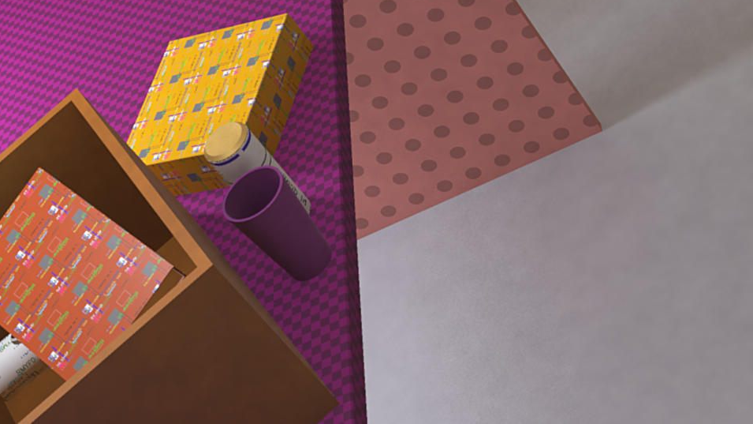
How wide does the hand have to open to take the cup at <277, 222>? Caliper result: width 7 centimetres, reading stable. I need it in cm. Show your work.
Physical size = 7.0 cm, as given
There's nothing to calculate: the width is 7.0 cm.
